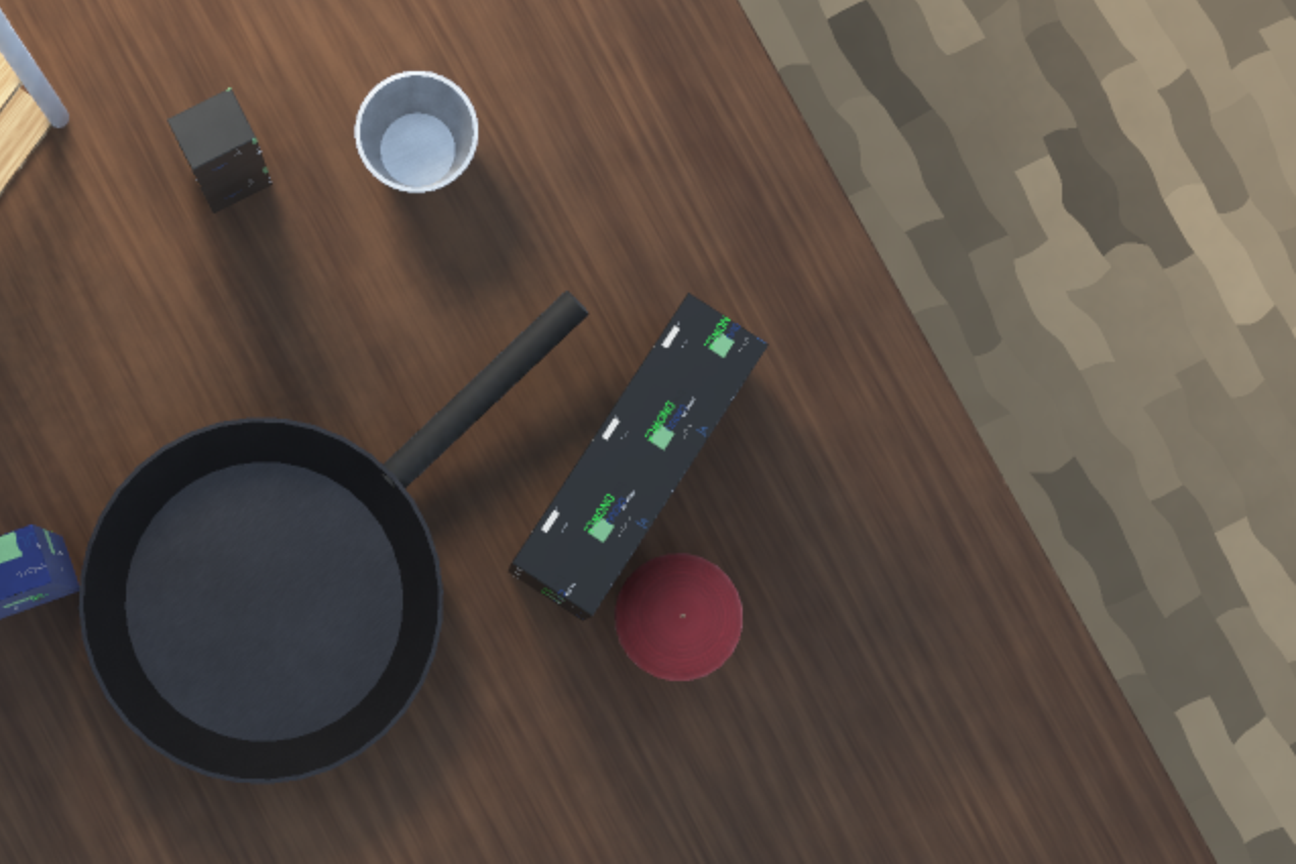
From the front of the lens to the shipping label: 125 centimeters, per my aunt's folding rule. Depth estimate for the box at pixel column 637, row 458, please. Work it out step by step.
True size ~ 20.8 cm
Opposite edges: (546, 597), (727, 319)
Apparent size = sqrt((727 - 546)**2 + (597 - 319)**2) = 332 px
Focal length ~ 3540 px
Depth = focal length * true size / apparent size = 3540 * 20.8 / 332 = 221.8 cm
